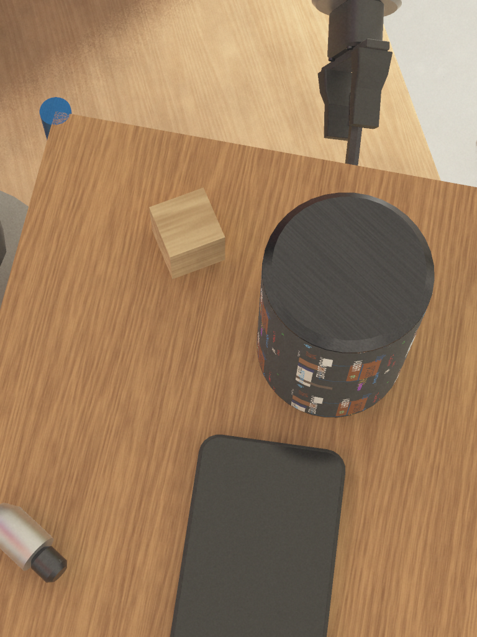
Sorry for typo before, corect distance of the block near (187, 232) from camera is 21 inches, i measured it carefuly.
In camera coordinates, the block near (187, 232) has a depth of 21 inches.
